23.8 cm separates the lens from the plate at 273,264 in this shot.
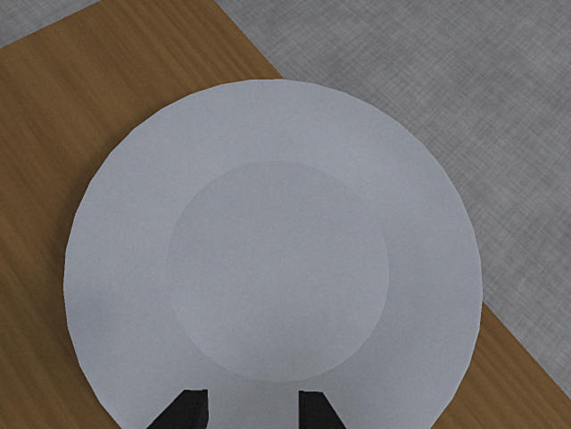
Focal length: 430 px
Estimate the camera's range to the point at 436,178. 25 cm
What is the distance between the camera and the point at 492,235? 26.4 cm
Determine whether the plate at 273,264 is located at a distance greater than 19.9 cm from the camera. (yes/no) yes
